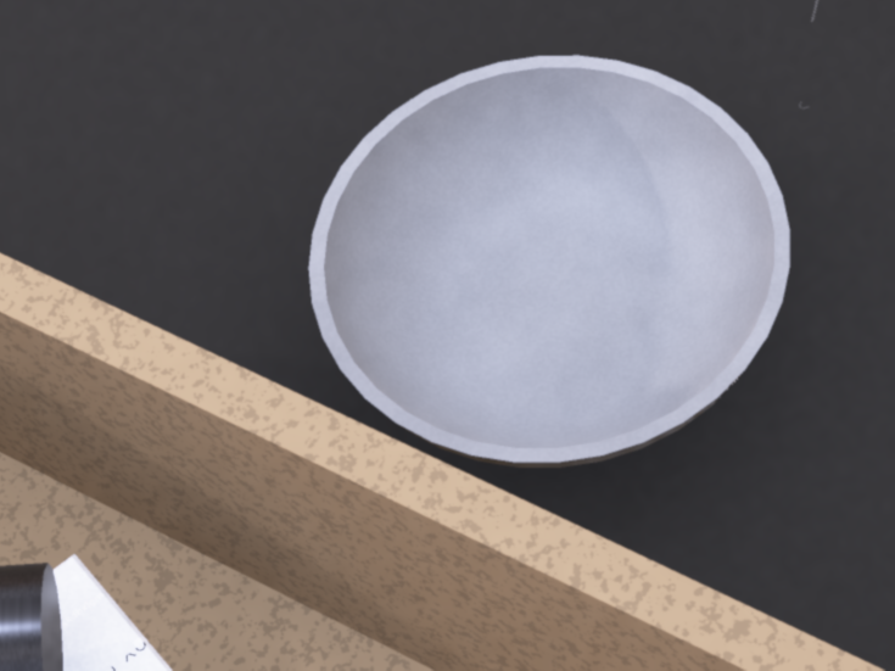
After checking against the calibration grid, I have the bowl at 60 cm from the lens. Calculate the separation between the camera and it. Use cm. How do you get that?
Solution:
Depth = 60.0 cm (given)
Answer: 60.0 cm
